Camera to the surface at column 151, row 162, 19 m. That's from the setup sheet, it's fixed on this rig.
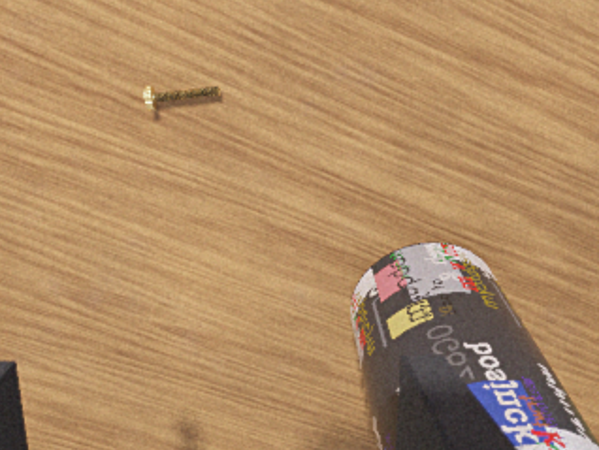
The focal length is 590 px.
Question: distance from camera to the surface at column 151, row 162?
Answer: Roughly 19 centimeters. The 19 m figure must have the wrong number or unit.

